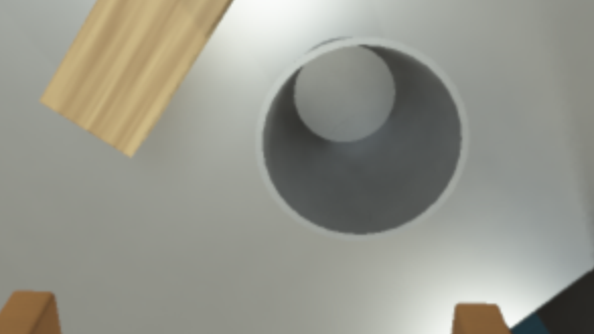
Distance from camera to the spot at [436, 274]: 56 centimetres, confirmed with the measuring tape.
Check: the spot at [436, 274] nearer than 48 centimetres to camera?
no
